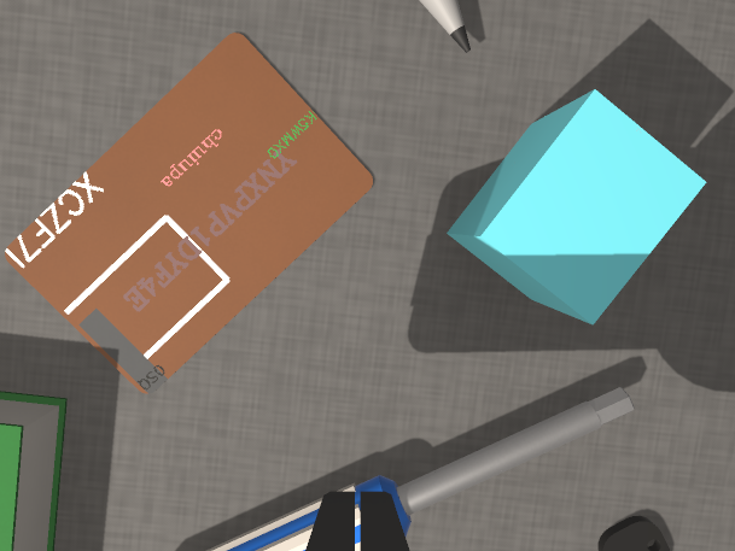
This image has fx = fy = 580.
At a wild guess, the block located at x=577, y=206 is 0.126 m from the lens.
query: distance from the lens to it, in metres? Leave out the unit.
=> 0.117
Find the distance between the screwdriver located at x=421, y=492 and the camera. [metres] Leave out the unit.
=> 0.151
